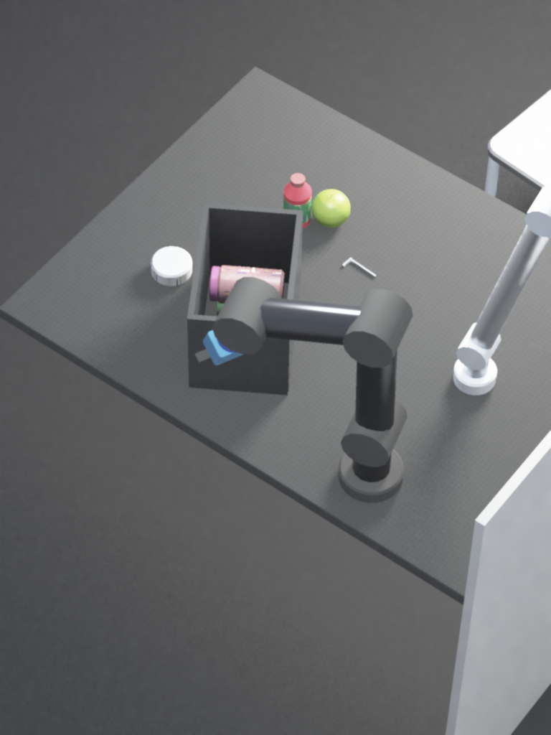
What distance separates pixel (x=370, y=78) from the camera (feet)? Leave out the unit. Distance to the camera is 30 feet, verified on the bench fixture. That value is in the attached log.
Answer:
30
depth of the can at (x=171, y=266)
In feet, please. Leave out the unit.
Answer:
22.7
